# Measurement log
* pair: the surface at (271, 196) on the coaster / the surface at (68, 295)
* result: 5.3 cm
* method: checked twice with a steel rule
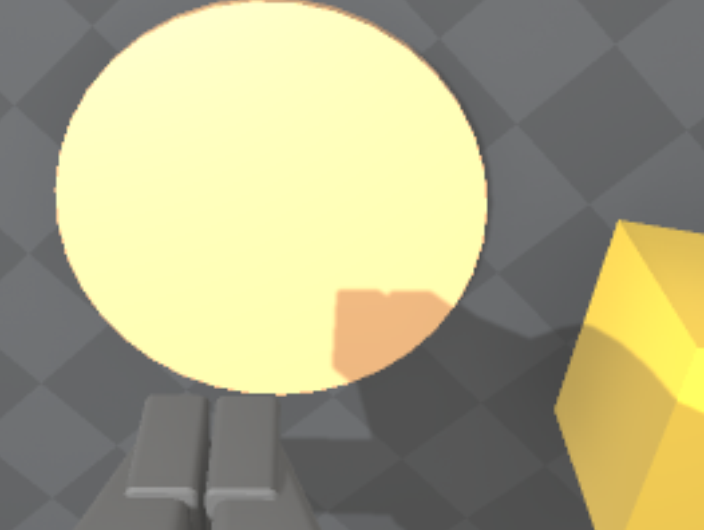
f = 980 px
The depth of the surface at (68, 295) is 21.4 cm.
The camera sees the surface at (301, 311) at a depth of 21.2 cm.
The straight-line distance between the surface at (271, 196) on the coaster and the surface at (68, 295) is 5.3 cm.
